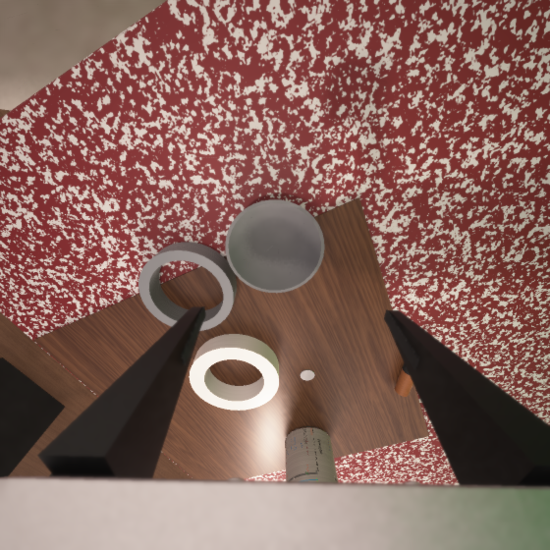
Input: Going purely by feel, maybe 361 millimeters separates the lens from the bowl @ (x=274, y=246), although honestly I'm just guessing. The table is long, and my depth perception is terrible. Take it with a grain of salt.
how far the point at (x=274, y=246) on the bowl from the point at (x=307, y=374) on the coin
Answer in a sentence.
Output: Measured point to point, the point at (x=274, y=246) on the bowl and the point at (x=307, y=374) on the coin are 192 millimeters apart.
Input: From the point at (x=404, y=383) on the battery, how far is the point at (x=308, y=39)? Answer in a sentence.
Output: Going straight from the point at (x=404, y=383) on the battery to the point at (x=308, y=39) covers 375 millimeters.
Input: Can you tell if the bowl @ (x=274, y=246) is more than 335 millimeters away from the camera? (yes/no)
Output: no
